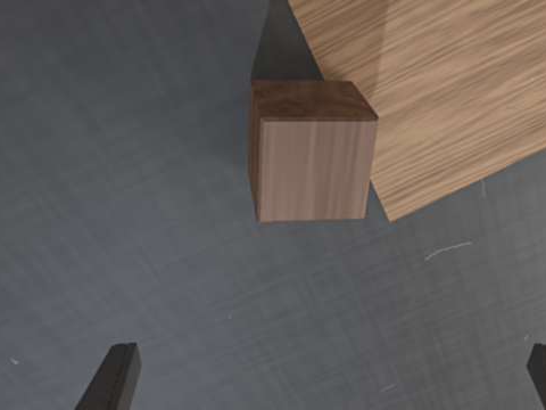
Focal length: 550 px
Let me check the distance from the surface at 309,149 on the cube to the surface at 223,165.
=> 0.055 m
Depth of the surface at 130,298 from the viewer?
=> 0.257 m
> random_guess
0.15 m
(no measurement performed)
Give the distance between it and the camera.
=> 0.257 m
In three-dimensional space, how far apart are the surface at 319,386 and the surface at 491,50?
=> 0.195 m
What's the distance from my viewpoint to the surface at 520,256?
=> 0.275 m
